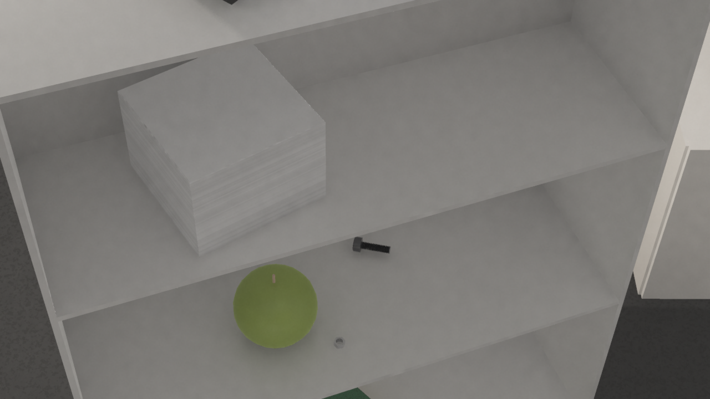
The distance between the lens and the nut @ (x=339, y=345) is 110cm.
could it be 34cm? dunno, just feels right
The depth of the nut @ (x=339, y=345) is 110cm.
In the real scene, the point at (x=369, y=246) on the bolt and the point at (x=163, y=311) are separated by 21cm, point to point.
